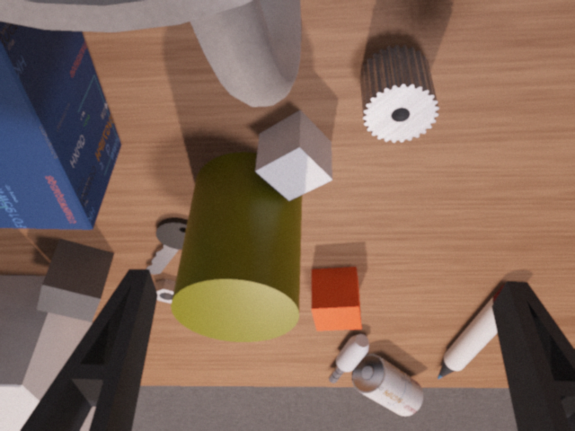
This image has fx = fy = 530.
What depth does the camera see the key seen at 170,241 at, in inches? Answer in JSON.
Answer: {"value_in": 9.9}
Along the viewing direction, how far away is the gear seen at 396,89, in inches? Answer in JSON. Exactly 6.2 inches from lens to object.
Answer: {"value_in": 6.2}
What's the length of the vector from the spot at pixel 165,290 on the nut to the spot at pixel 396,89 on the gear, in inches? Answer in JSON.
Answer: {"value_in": 6.9}
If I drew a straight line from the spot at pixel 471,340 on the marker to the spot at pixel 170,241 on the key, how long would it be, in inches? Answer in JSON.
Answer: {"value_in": 7}
